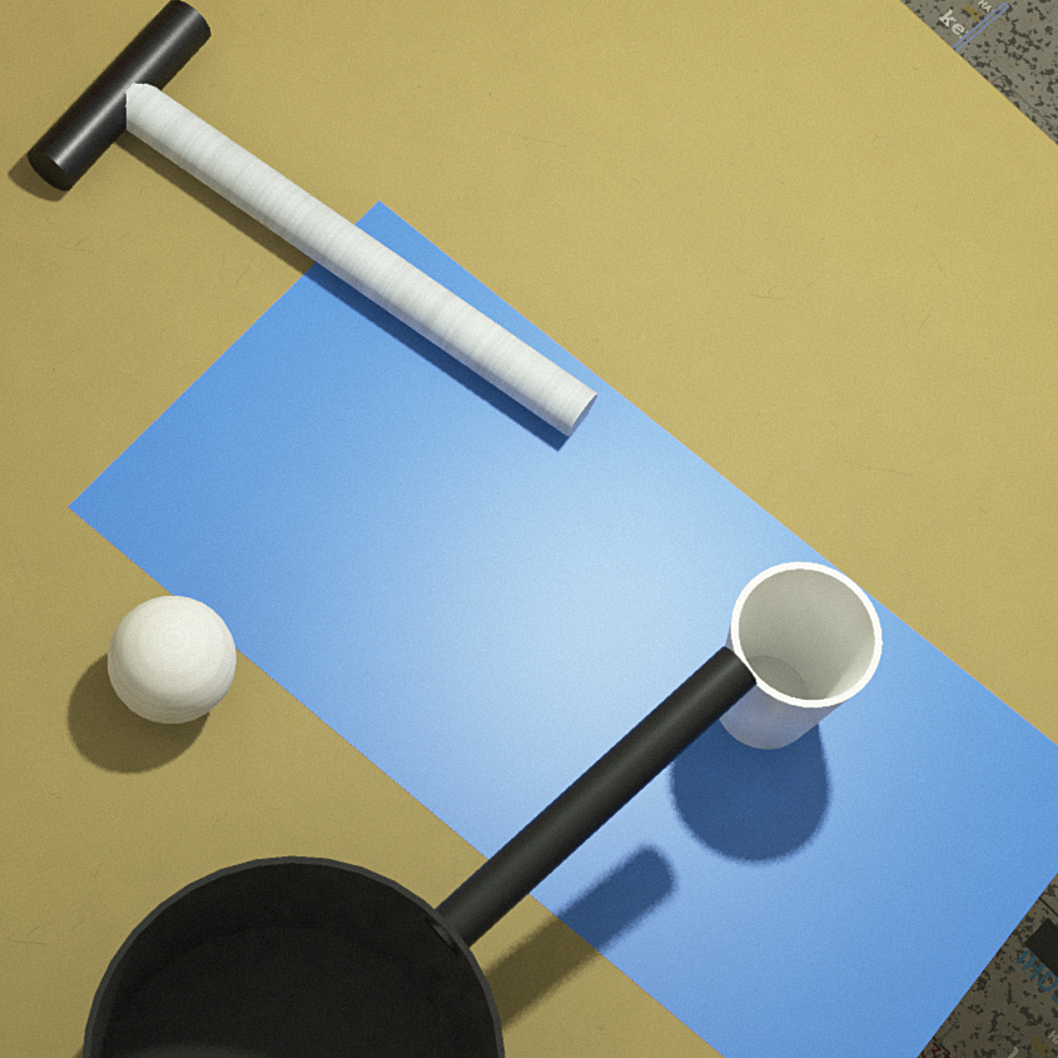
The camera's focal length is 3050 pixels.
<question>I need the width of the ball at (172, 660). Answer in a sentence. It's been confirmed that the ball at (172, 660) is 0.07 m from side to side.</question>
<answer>In reality, the ball at (172, 660) is 0.07 m wide.</answer>
